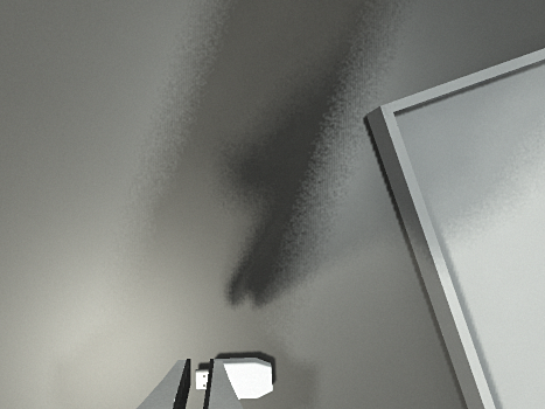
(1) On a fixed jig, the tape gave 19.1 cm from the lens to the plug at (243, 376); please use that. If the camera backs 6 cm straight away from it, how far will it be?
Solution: That comes to 25.1 cm.
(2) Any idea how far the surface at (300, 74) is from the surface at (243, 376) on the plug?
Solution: It comes to 11.9 cm.
